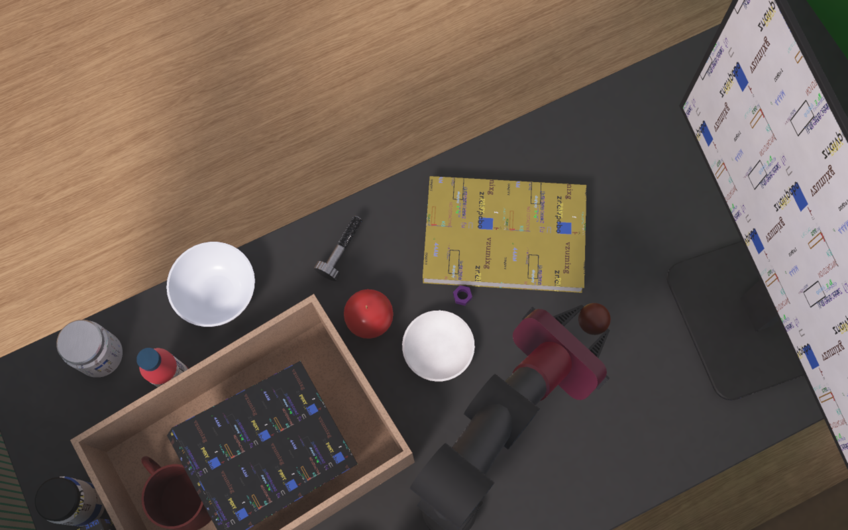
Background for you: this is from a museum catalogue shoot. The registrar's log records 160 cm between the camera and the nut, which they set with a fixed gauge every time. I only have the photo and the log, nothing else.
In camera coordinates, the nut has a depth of 160 cm.
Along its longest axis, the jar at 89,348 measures 11 cm.
